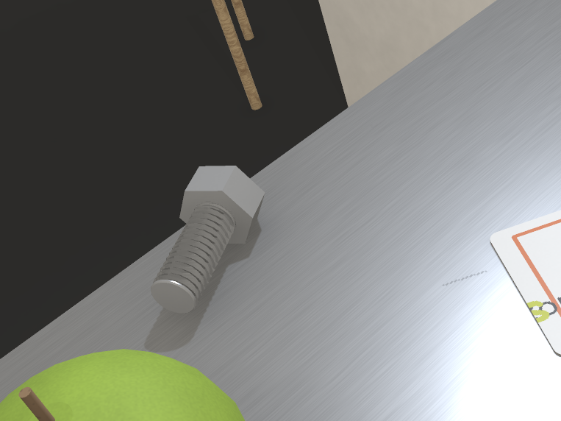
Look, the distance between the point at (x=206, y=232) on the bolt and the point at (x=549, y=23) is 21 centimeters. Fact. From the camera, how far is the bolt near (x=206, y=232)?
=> around 32.1 centimeters
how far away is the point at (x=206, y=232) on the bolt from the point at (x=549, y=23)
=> 21 centimeters
